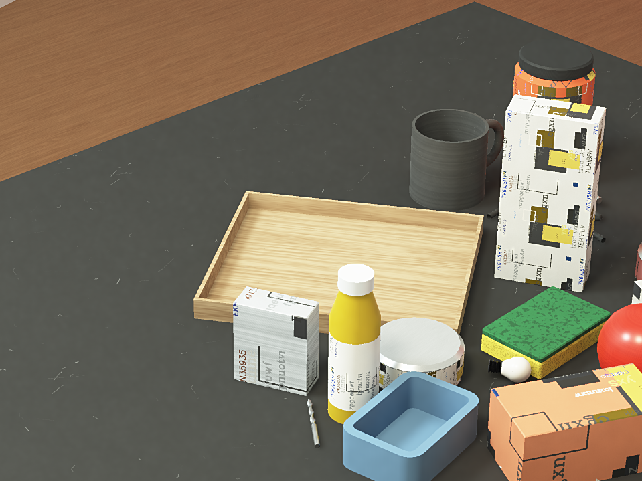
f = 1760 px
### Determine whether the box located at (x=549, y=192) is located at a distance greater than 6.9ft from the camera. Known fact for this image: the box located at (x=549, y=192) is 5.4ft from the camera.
no

